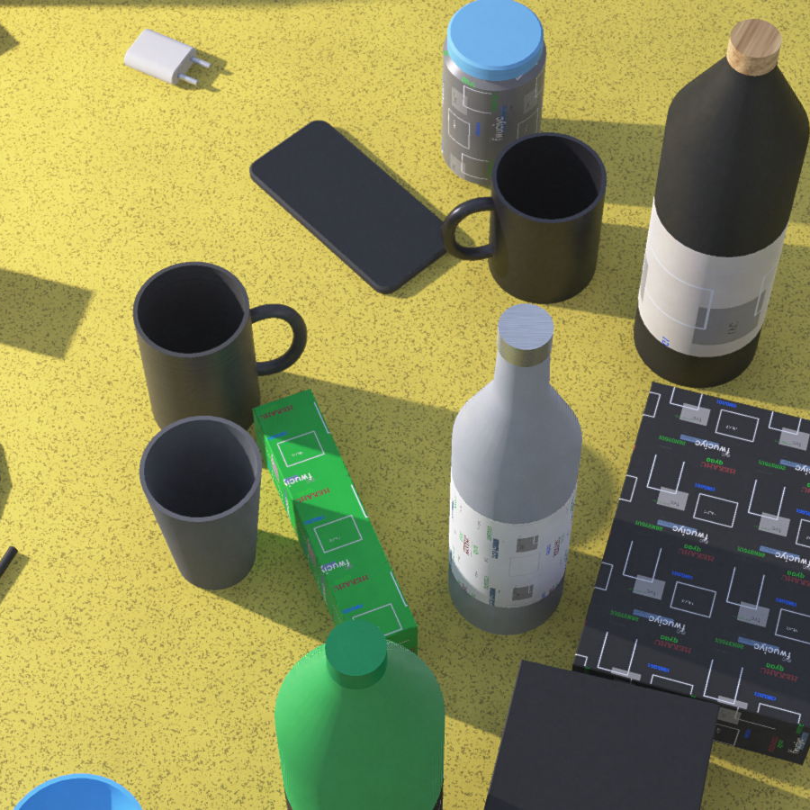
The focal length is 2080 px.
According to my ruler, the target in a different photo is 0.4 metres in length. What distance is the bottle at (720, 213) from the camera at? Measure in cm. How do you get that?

True span ~ 8.6 cm
Edge pixels: (656, 186), (789, 219)
Span in the image = sqrt((789 - 656)**2 + (219 - 186)**2) = 137 px
Distance = focal length * true span / span in the image = 2080 * 8.6 / 137 = 130.6 cm
